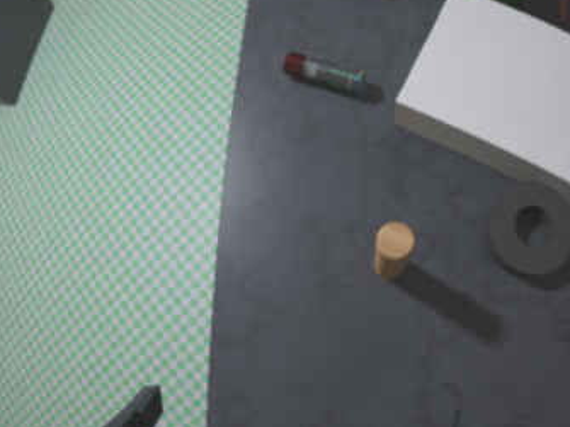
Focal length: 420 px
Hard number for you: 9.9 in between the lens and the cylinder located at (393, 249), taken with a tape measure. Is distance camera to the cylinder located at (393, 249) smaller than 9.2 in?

Nope

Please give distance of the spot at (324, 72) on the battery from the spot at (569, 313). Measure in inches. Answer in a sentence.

It comes to 12.4 in.

